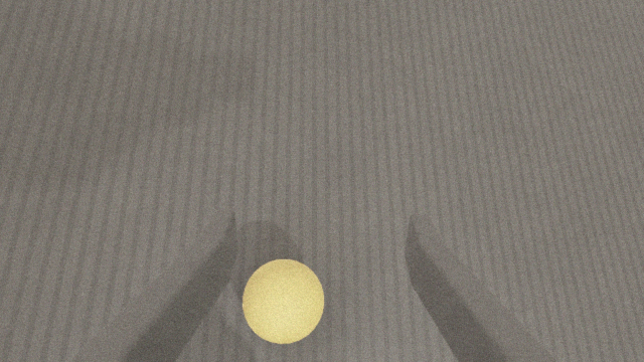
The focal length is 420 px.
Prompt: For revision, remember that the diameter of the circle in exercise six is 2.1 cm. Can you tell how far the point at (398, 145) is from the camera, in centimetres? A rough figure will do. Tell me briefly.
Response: Looks like 37 cm.

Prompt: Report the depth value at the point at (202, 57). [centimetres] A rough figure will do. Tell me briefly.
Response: 36 cm.

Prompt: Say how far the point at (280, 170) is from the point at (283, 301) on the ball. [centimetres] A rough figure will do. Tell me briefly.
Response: My estimate is 12 cm.

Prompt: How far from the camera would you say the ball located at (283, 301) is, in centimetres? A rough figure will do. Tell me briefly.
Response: Close to 25 cm.

